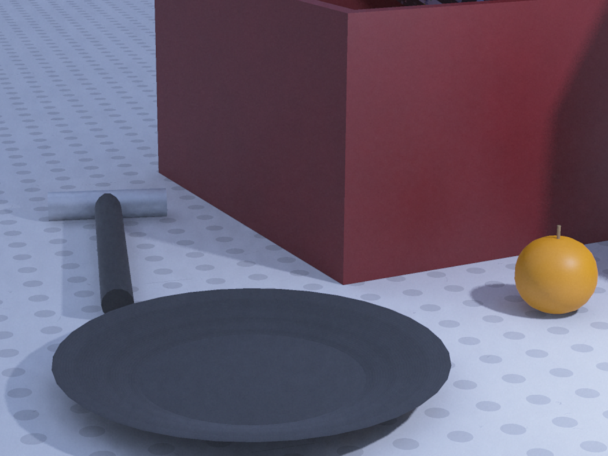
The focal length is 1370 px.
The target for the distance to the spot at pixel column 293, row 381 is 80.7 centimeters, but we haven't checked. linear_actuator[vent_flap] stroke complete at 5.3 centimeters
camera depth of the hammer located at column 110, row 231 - 115.6 centimeters
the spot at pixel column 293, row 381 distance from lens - 91 centimeters
